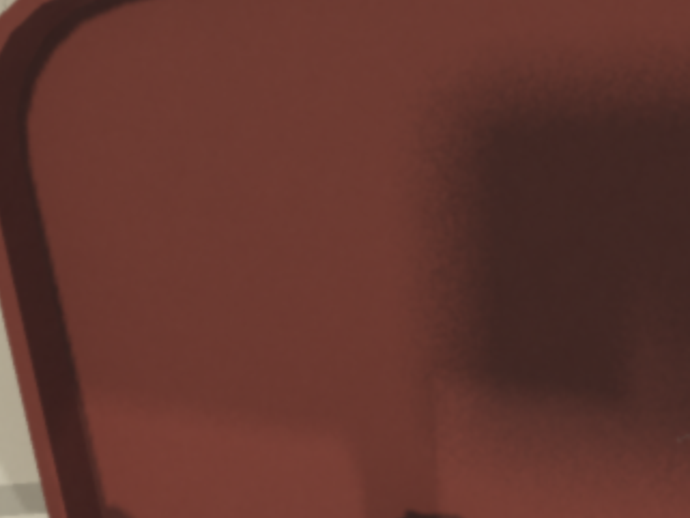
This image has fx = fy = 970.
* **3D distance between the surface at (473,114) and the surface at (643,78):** 19 millimetres.
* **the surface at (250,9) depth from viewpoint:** 117 millimetres.
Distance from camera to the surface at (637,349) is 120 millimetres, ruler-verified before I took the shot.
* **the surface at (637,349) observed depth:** 120 millimetres.
